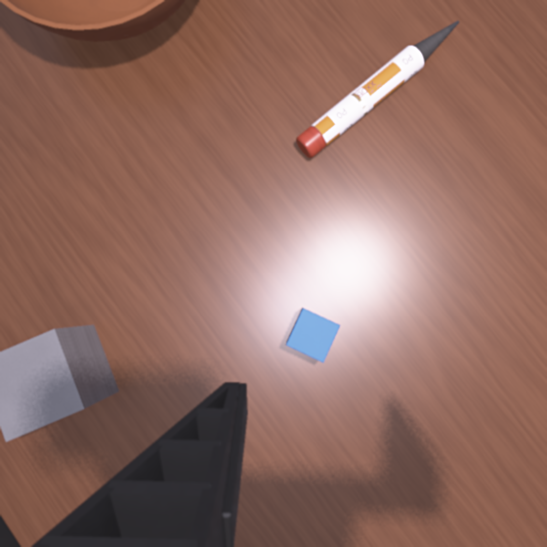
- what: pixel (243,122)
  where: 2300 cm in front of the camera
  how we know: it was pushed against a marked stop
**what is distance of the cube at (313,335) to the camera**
27.4 cm

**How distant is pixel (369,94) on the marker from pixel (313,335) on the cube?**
16.9 cm

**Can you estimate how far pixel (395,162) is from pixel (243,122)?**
11.4 cm

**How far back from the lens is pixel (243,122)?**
2300 cm can't be right. It looks like about 31.4 cm.

